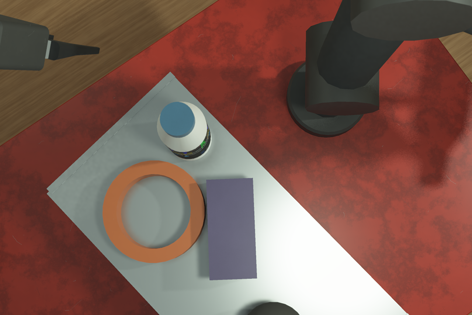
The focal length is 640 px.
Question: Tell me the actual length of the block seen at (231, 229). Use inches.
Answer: Around 3.9 in long.

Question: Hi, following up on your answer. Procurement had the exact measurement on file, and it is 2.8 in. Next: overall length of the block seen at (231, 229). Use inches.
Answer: 2.8 in.

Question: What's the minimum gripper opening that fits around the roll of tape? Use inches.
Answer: 3 in wide.

